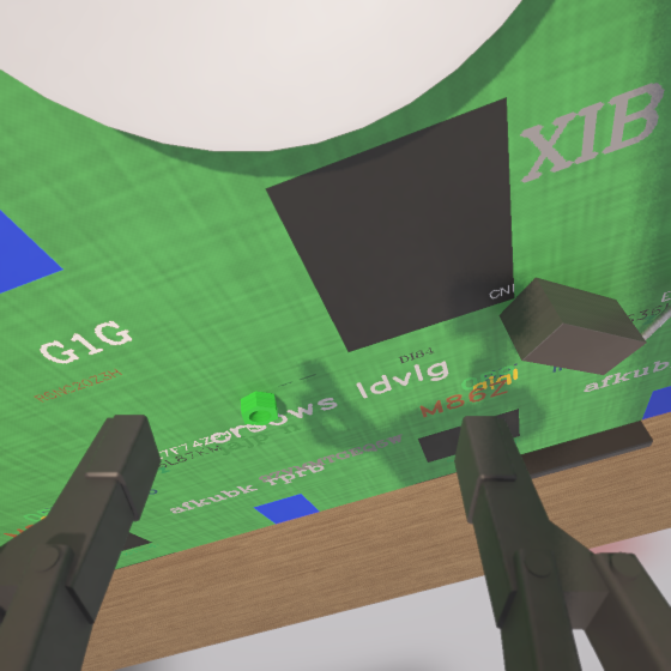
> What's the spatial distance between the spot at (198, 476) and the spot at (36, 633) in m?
0.282 m
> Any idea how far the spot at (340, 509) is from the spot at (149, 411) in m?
2.388 m
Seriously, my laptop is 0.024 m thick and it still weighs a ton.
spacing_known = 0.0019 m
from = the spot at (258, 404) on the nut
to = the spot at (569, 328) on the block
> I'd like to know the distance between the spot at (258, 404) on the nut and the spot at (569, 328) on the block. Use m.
I think there's been a mix-up: it looks like 0.163 m, not 0.0019 m.
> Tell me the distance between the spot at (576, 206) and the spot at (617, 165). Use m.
0.021 m
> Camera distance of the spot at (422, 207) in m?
0.206 m
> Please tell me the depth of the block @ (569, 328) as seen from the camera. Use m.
0.235 m
